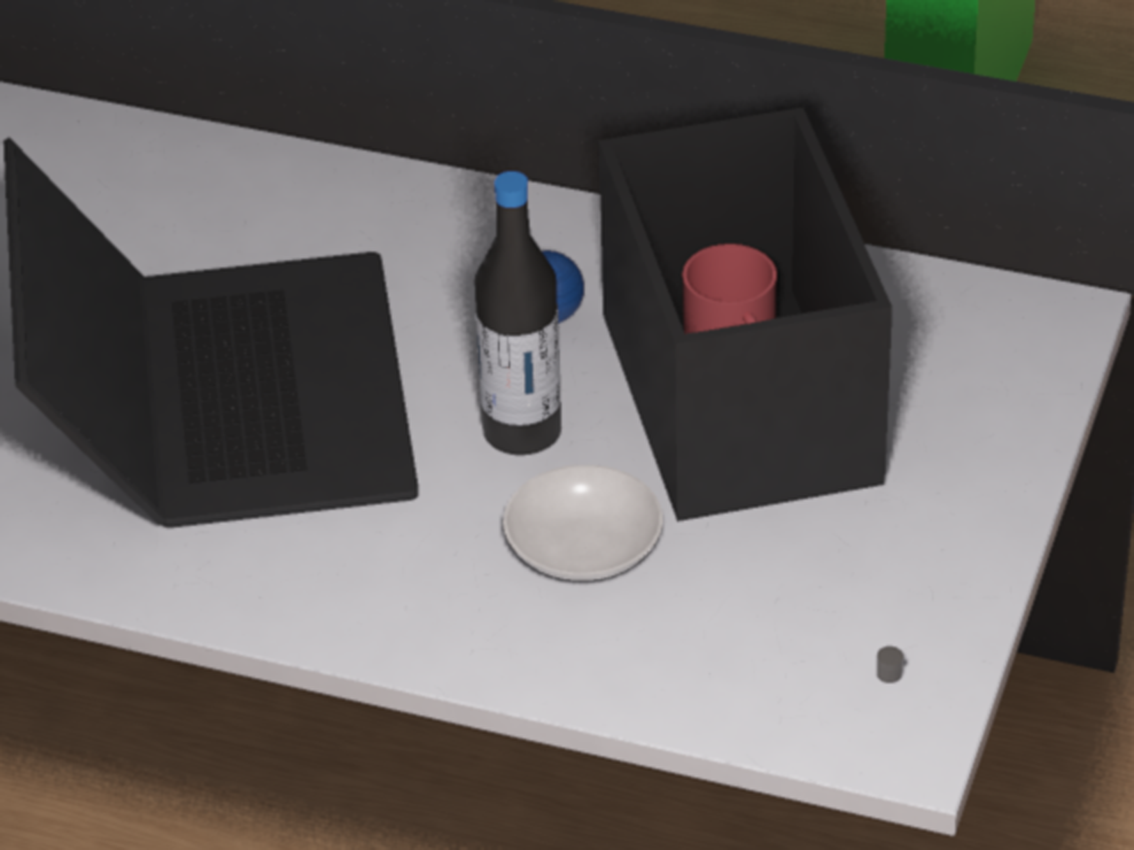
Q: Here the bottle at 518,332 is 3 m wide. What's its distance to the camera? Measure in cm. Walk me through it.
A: 3 m can't be right, so I'll go by the picture.
True span ≈ 7.3 cm
Endpoints: (477, 315), (557, 311)
Span in pixels = √((557 - 477)² + (315 - 311)²) = 80 px
Focal length ≈ 3820 px
Distance = focal length · true span / span in pixels = 3820 · 7.3 / 80 = 348.6 cm
